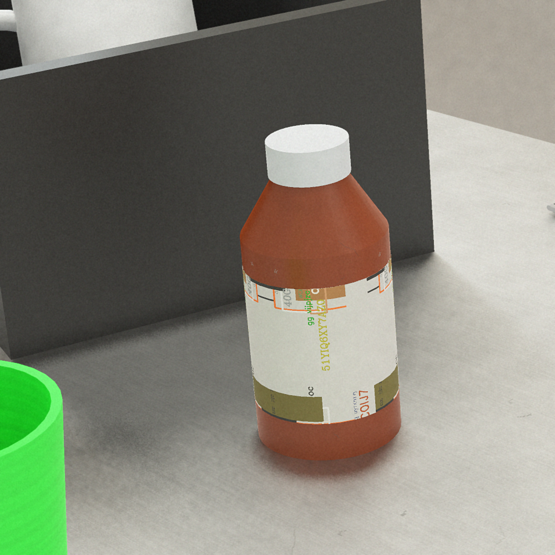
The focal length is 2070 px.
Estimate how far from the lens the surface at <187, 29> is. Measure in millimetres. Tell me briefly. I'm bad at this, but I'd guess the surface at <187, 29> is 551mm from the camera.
Looks like 980mm.
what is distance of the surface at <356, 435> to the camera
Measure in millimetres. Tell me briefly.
759mm.
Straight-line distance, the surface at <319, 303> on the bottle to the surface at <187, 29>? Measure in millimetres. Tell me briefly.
Straight line: 281mm.
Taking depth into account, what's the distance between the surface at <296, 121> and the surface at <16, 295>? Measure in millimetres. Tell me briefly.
Roughly 140mm in a straight line.
